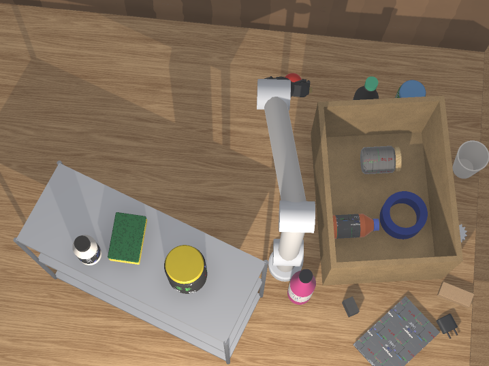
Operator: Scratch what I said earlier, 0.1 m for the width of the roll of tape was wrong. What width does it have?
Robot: 0.12 m
